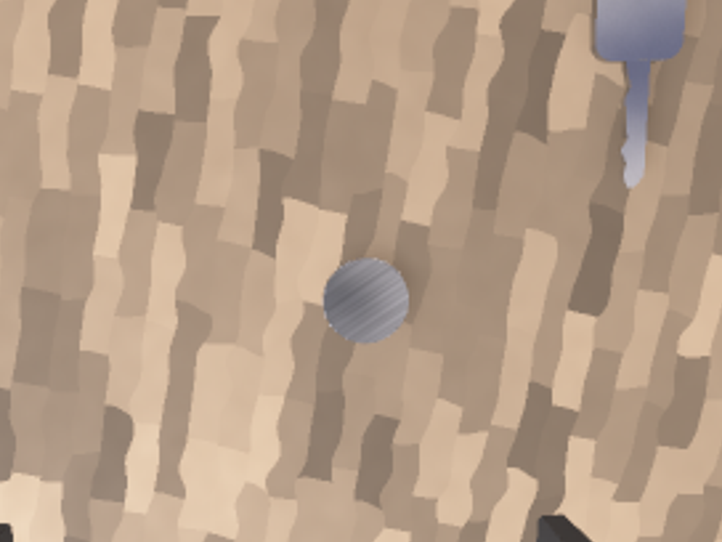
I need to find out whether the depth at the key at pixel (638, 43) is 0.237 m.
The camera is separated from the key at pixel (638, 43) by 0.221 m.
